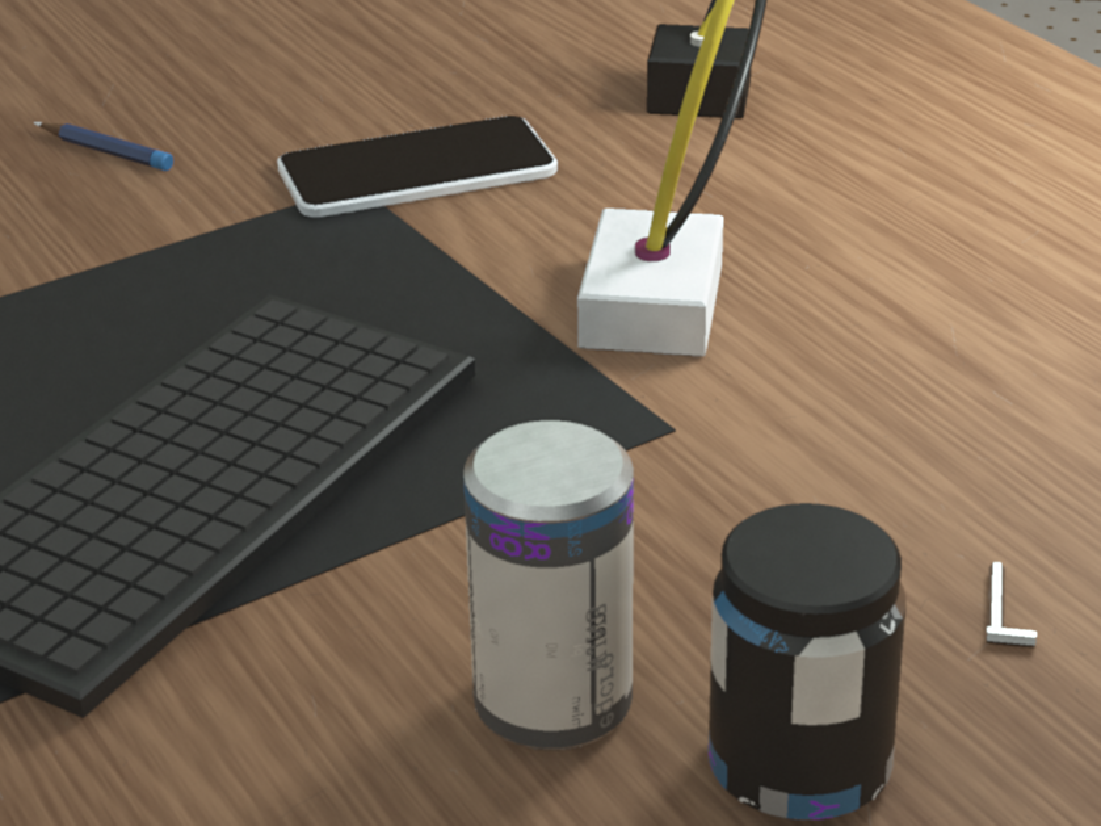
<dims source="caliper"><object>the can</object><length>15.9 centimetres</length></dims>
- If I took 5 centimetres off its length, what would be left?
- 10.9 centimetres
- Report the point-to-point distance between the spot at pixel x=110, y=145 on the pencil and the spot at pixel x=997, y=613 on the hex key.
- 78 centimetres
